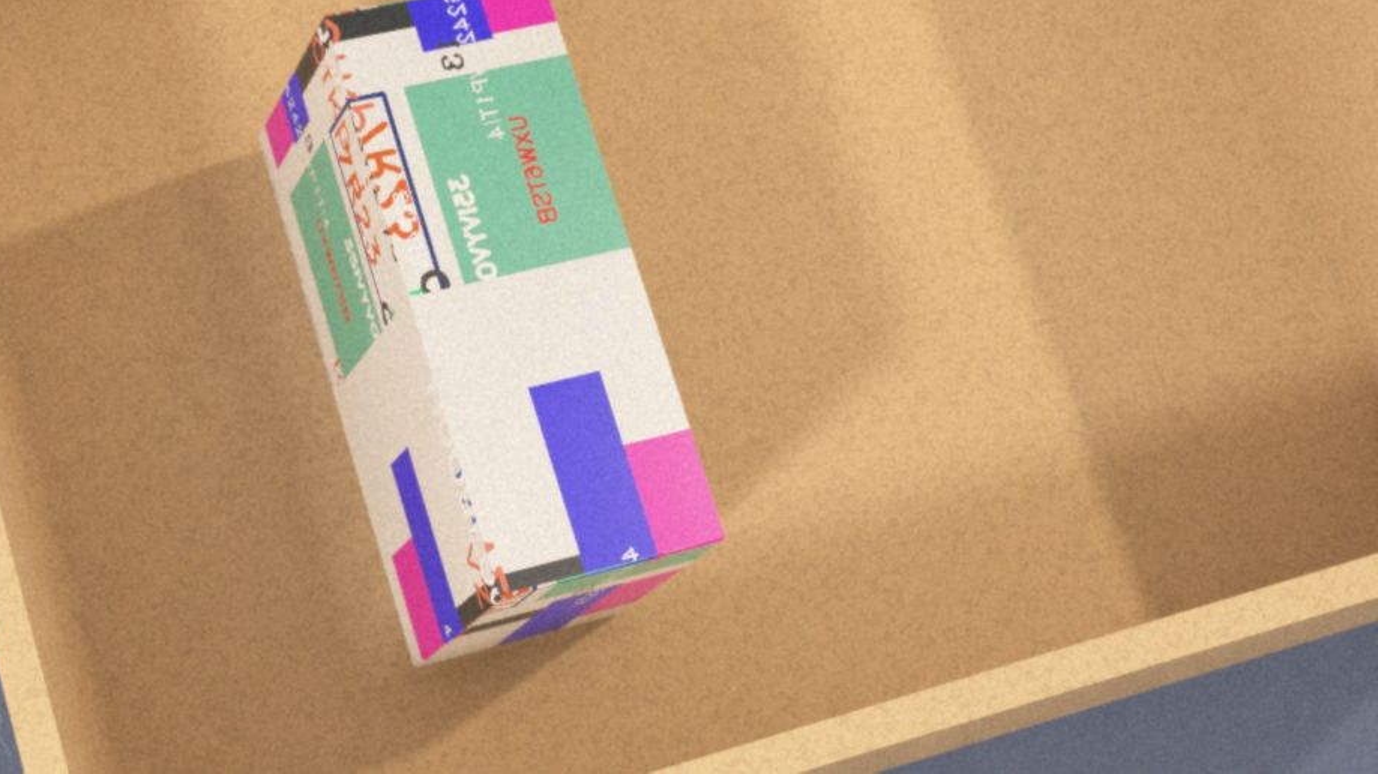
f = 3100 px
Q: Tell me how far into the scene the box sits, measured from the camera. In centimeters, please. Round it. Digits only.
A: 79
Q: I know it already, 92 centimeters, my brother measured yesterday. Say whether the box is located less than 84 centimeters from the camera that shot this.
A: No.
